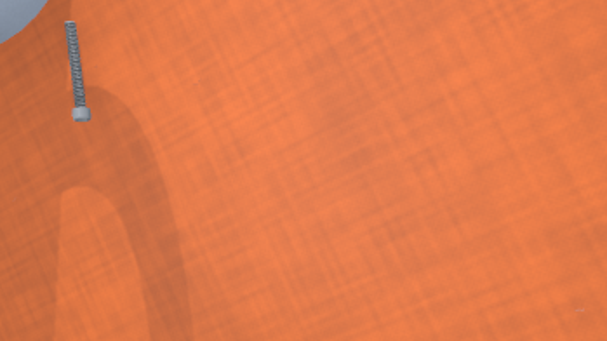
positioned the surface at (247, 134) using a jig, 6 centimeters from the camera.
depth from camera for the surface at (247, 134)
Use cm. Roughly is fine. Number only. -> 6
